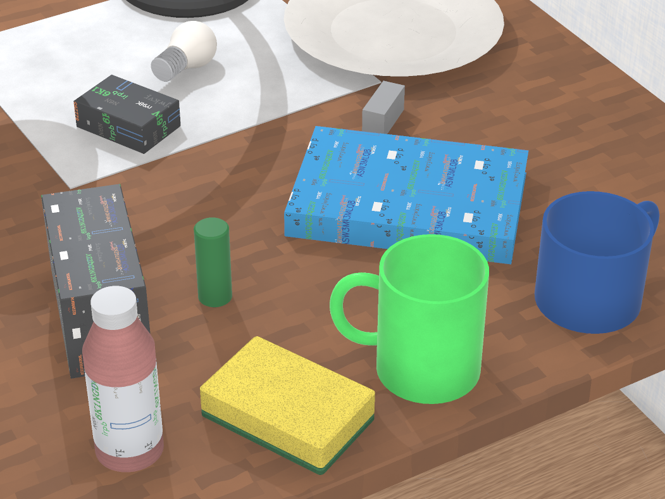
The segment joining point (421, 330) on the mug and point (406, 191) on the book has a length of 9.3in.
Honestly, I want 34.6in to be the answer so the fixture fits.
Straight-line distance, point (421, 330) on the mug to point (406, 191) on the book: 9.3in.
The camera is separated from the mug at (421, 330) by 43.8in.
